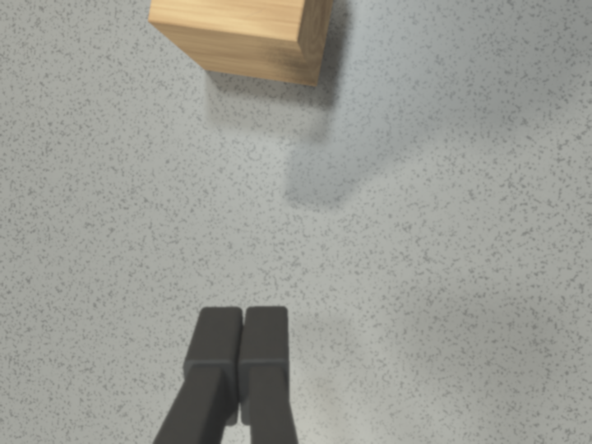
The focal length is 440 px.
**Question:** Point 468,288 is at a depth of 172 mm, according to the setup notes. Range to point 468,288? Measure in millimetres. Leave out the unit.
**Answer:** 172

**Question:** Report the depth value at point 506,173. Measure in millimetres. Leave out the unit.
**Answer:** 169

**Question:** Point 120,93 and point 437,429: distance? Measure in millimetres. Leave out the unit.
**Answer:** 193

